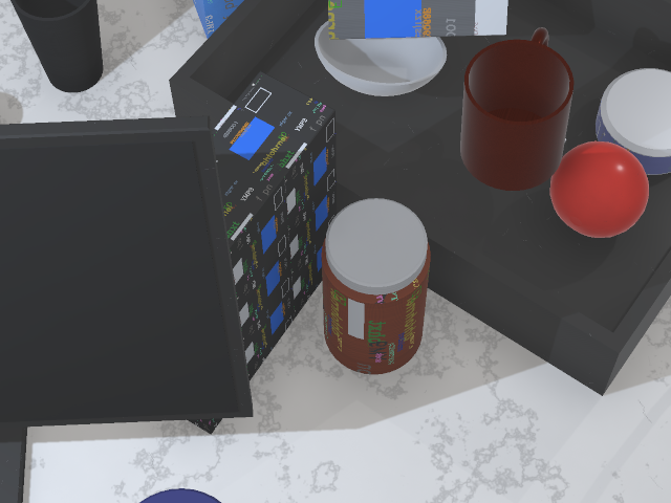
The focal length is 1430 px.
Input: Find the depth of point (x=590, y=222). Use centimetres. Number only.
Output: 107.4
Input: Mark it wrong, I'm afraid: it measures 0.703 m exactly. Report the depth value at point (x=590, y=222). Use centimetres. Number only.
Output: 70.3
